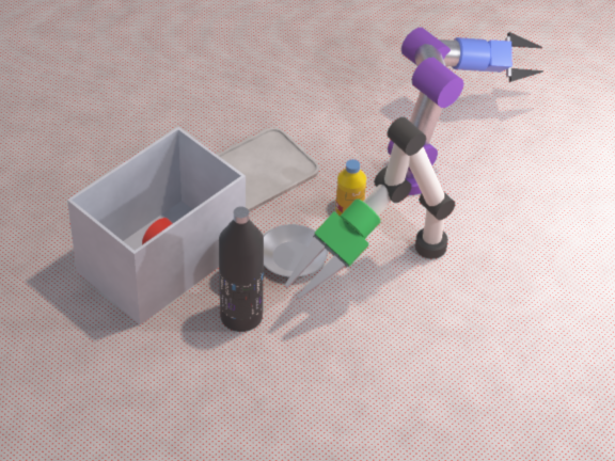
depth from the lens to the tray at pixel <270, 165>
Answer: Roughly 339 cm
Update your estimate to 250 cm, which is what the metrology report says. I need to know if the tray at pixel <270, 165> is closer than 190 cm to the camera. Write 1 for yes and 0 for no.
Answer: 0
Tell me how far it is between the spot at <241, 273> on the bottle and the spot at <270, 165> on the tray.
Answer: Roughly 37 cm
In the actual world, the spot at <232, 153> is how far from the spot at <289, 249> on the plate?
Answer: Roughly 23 cm
